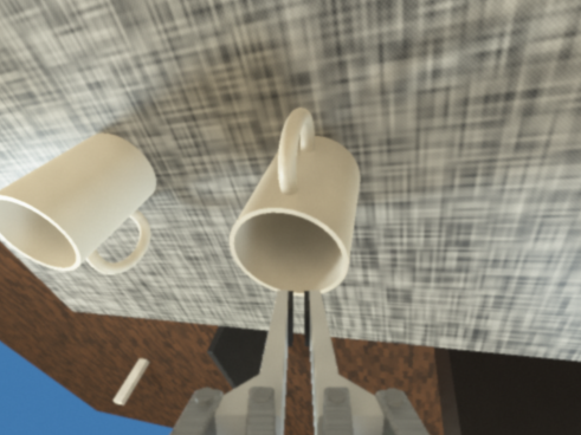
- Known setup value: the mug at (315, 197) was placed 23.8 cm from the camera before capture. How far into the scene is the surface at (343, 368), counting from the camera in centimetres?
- 291 cm.
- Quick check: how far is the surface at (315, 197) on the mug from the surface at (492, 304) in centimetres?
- 32.3 cm.
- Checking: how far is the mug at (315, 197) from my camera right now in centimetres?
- 23.8 cm.
